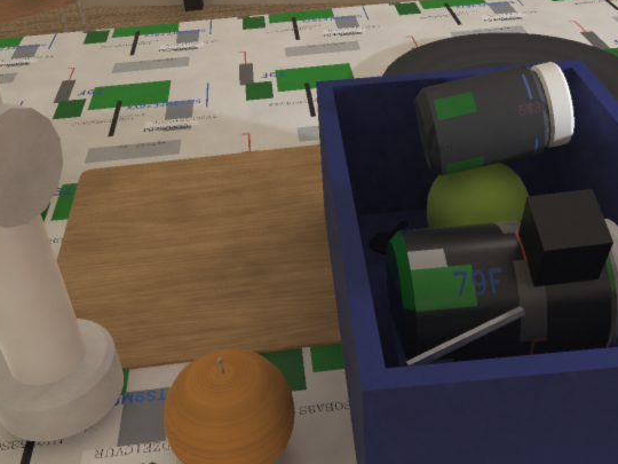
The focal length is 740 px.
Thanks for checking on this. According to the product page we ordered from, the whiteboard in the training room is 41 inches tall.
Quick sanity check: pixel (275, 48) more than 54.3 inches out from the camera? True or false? False.
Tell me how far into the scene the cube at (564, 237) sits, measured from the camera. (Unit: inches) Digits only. 15.1
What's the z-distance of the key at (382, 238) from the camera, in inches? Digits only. 22.7
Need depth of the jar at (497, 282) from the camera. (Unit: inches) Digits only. 16.2
